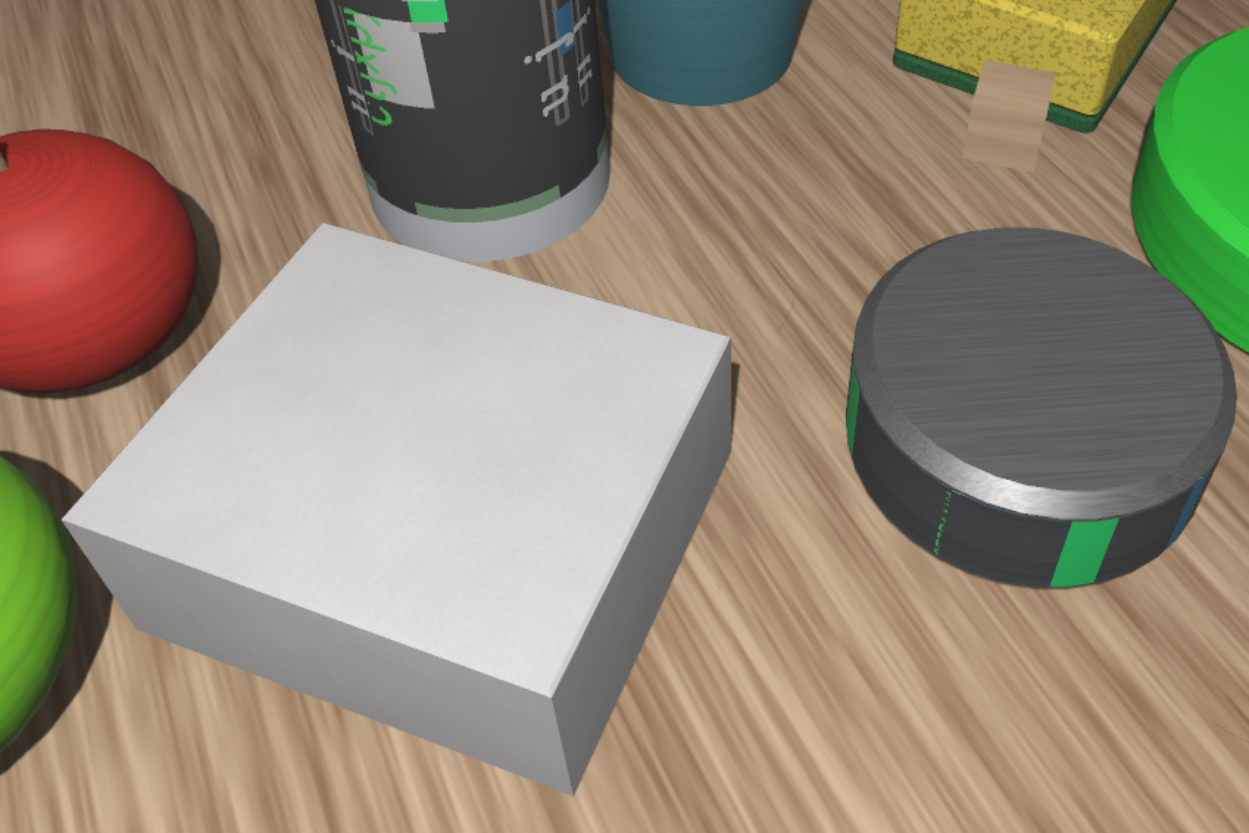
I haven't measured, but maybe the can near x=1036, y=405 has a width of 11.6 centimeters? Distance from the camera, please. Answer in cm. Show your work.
True size ≈ 8.0 cm
Edges: (853, 339), (1211, 473)
Size in pixels = √((1211 − 853)² + (473 − 339)²) = 382 px
Focal length ≈ 1250 px
Depth = focal length × true size / size in pixels = 1250 × 8.0 / 382 = 26.2 cm
